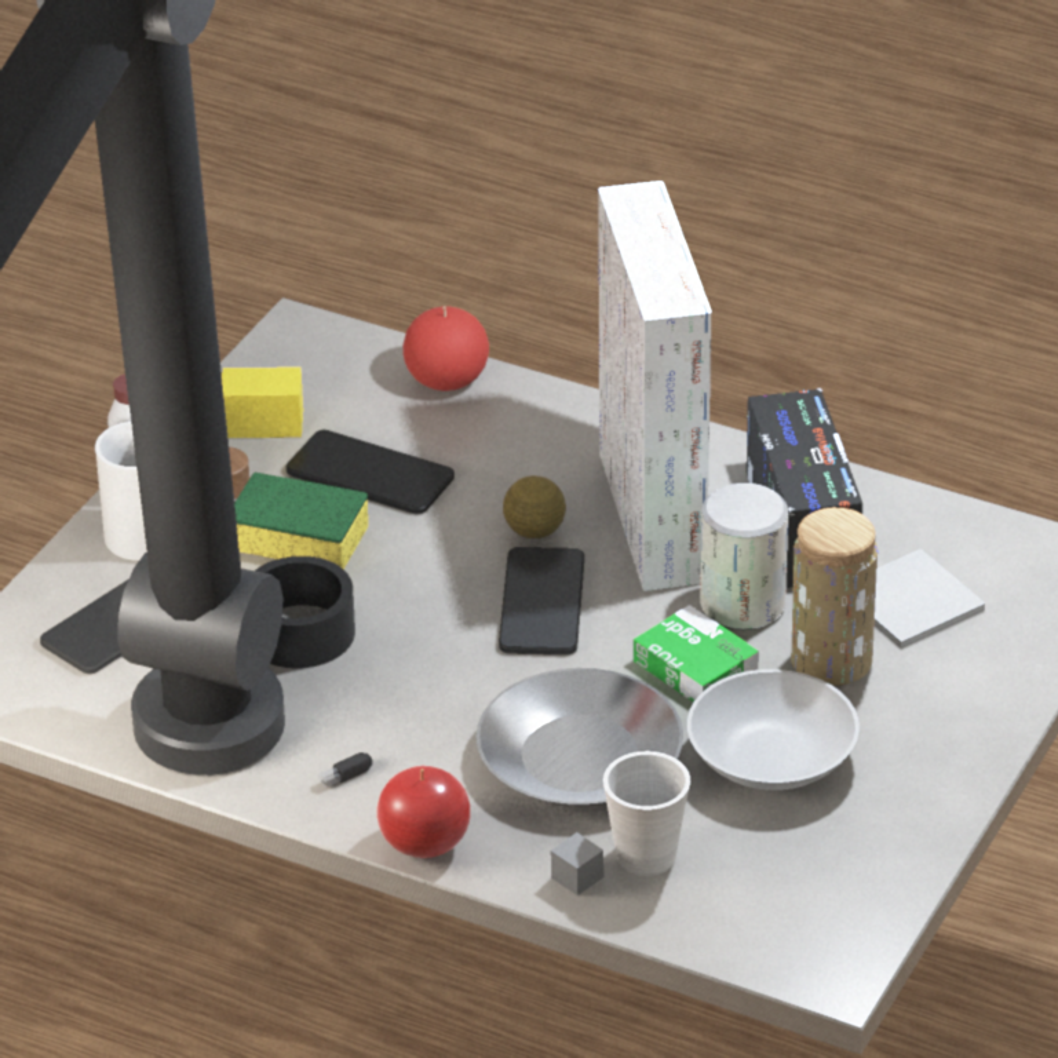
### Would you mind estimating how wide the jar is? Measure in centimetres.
7 centimetres.

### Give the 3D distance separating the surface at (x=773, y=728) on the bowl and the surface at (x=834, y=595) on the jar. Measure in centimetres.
12 centimetres.

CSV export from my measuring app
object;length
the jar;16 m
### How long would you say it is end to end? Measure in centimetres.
That 16 m doesn't fit this picture. I'd estimate 16 centimetres.

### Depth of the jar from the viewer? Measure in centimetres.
354 centimetres.

